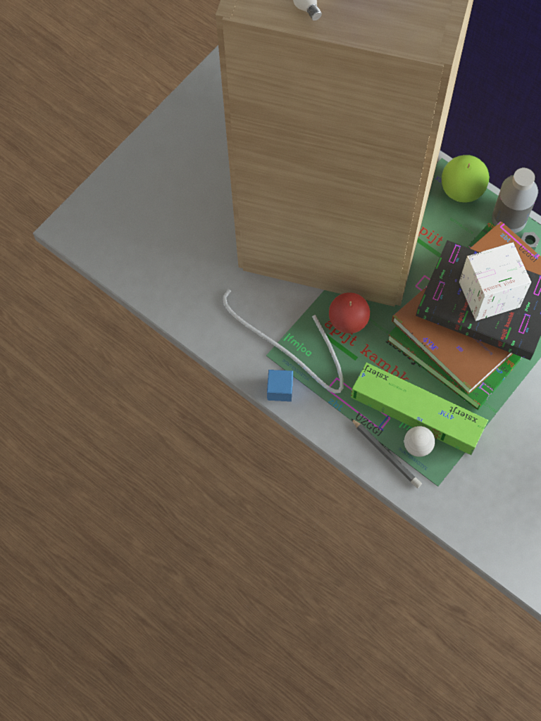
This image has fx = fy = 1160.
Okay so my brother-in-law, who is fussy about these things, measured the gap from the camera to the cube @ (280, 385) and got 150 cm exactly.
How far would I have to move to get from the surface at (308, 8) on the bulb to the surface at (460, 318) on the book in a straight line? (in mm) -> About 539 mm
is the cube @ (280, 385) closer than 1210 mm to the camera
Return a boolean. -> False
